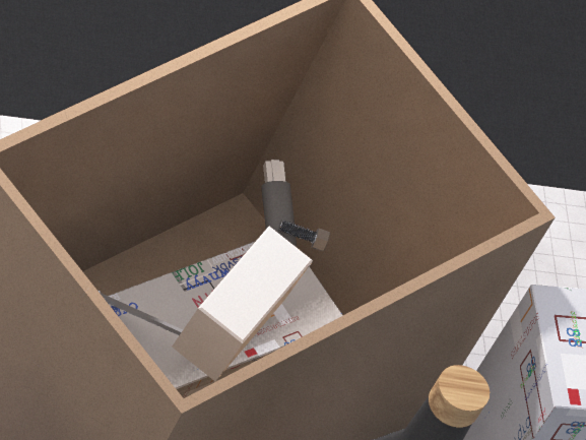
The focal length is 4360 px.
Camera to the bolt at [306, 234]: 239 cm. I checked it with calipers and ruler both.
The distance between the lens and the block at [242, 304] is 226 cm.
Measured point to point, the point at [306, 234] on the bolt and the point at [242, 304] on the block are 14 cm apart.
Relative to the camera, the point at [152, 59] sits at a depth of 331 cm.
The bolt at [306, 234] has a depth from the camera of 239 cm.
